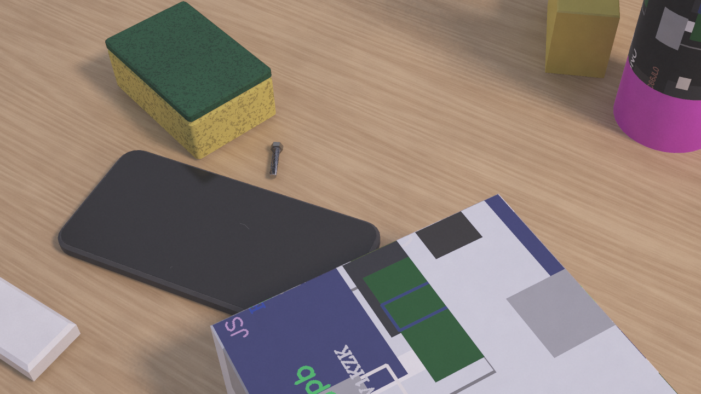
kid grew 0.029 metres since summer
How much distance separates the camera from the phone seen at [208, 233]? approx. 0.446 metres
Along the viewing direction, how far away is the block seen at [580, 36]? approx. 0.509 metres
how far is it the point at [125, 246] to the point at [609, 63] approx. 0.309 metres
